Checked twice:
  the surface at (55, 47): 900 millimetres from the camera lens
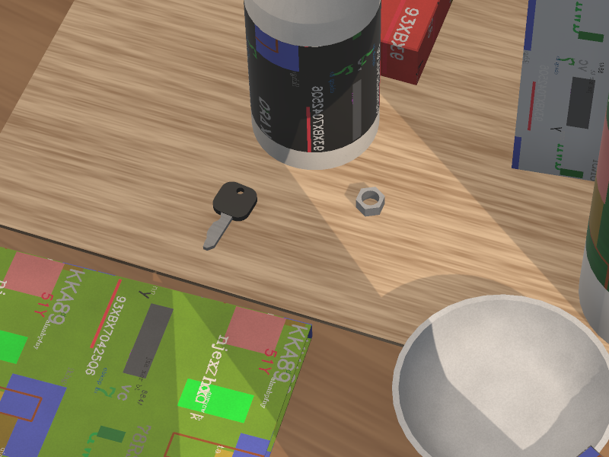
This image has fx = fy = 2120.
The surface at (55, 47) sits 900 millimetres from the camera.
